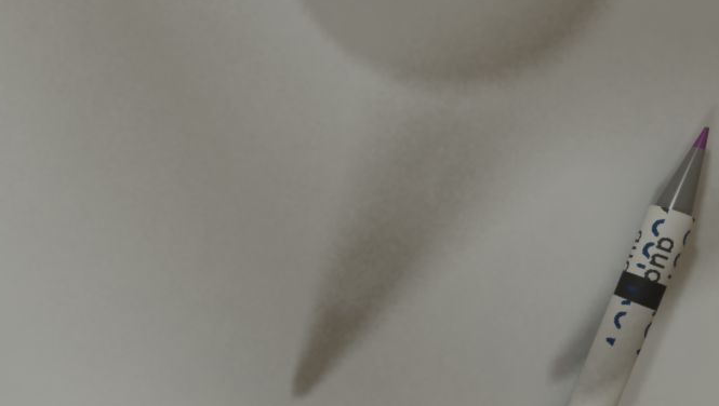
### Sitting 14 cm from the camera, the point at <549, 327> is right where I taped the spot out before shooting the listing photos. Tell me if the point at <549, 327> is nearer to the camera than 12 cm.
no

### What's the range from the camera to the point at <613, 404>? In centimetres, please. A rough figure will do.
13 cm from the camera.

